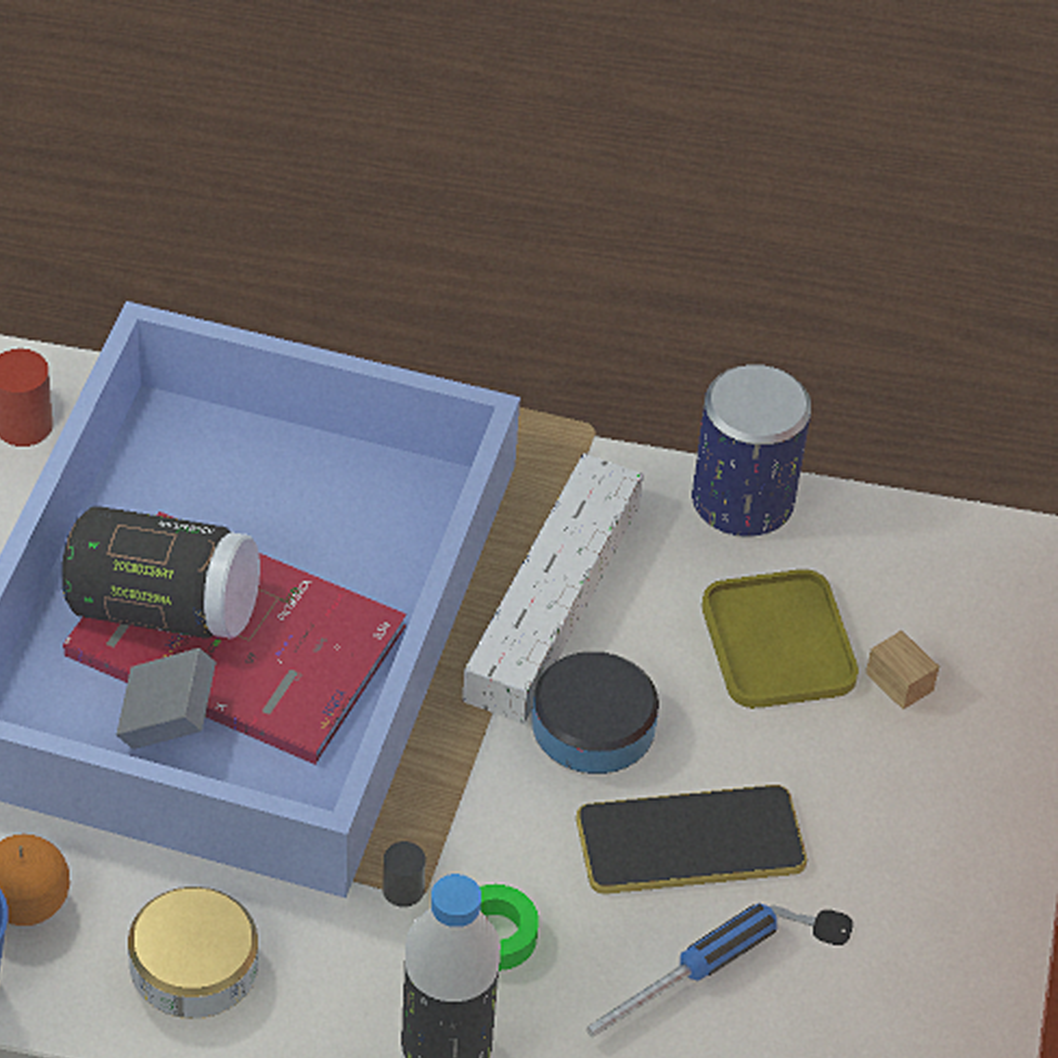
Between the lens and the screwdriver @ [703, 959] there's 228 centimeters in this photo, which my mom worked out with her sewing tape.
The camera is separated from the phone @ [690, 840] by 235 centimeters.
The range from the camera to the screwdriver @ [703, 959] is 228 centimeters.
